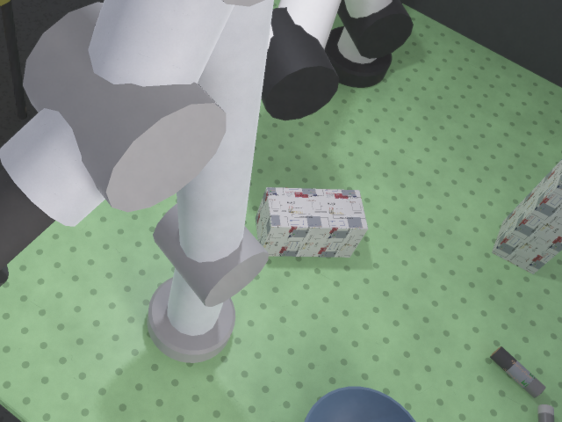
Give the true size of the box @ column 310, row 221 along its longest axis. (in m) It measures roughly 0.15 meters.
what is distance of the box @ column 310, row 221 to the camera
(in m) 0.86 meters, roughly.
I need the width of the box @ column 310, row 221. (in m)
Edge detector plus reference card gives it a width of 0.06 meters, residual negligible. 0.06 meters
